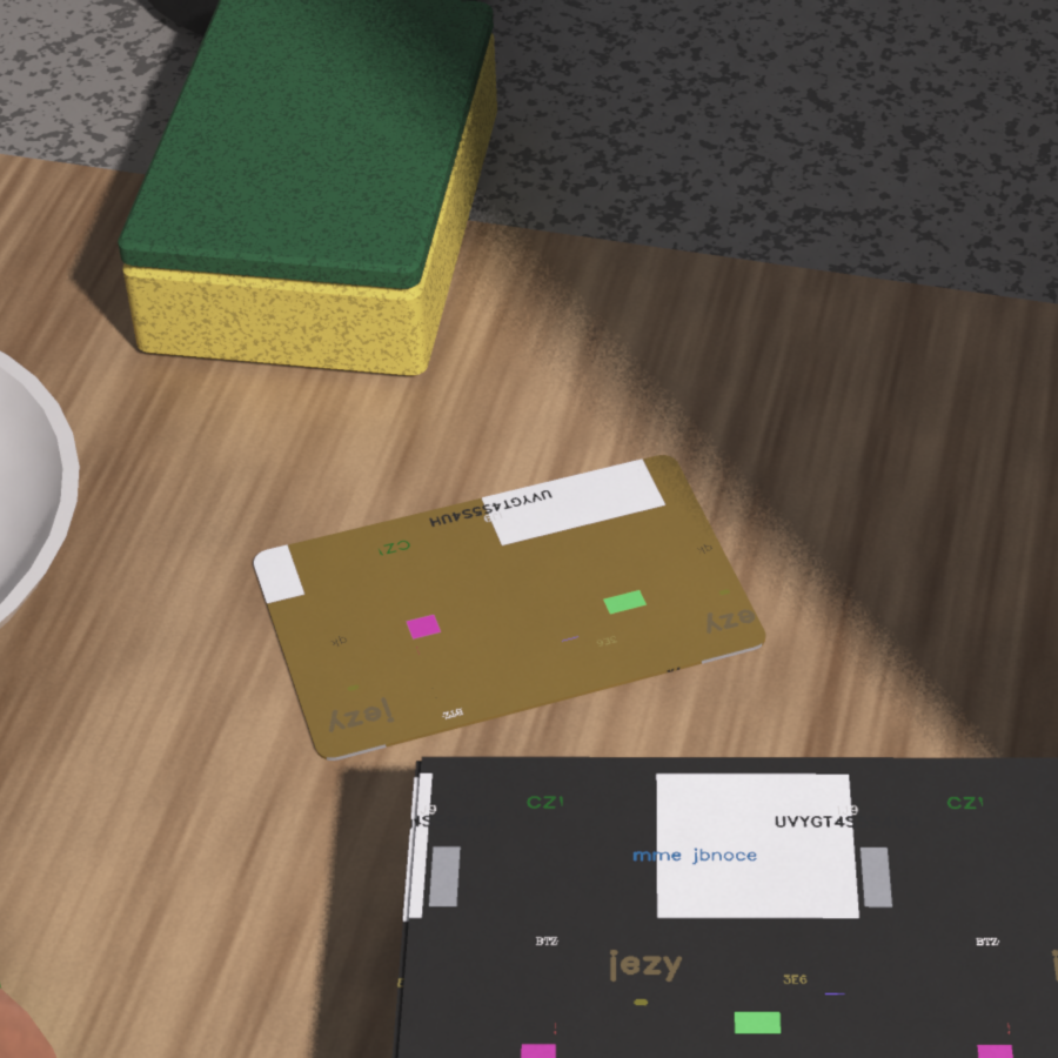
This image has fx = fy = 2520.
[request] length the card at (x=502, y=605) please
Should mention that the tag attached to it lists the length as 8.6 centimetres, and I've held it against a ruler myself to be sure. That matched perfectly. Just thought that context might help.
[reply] 8.6 centimetres end to end.
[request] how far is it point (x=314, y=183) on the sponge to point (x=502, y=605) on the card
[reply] 10.3 centimetres
